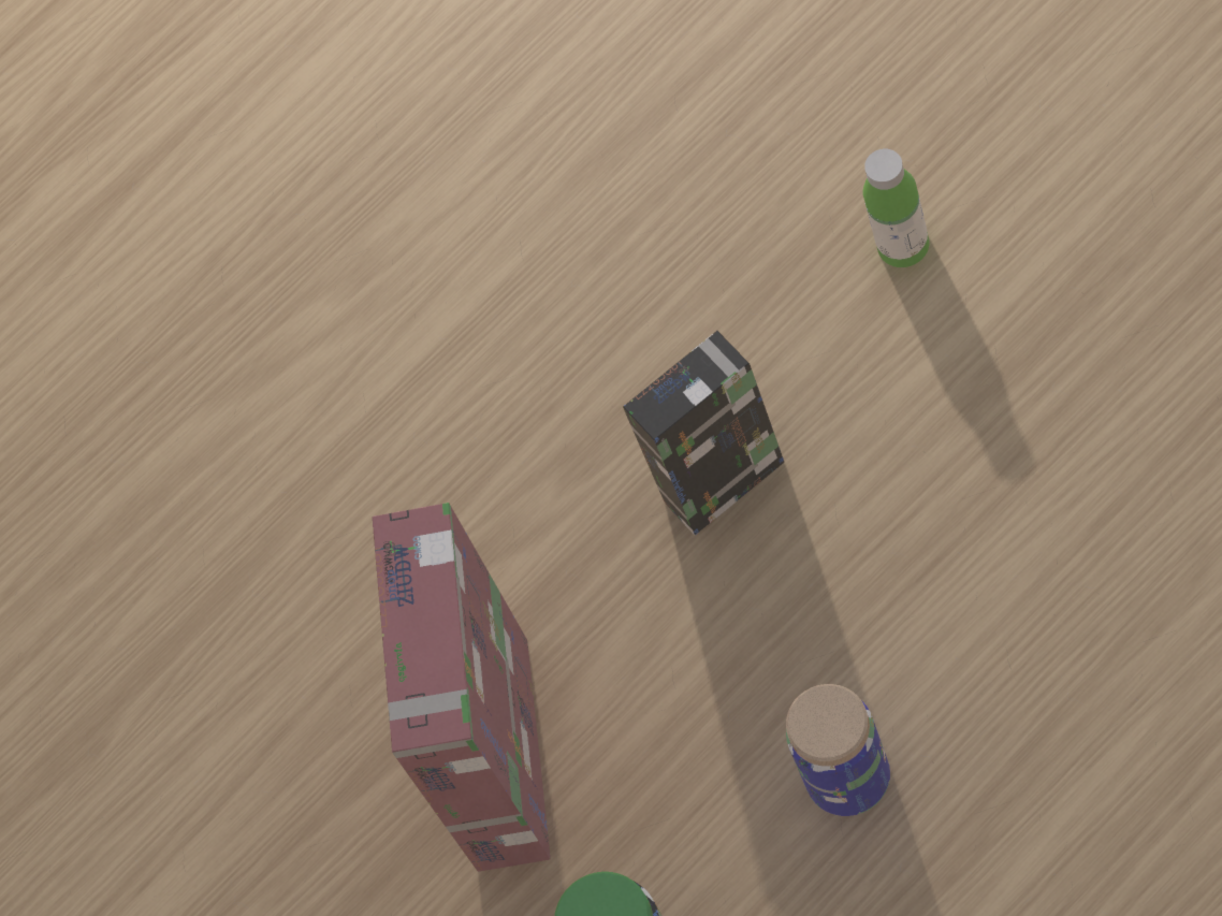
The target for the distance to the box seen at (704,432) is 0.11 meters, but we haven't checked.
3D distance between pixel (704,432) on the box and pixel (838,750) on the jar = 0.28 meters
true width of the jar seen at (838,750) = 0.06 meters
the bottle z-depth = 2.81 meters
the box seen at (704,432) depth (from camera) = 2.72 meters
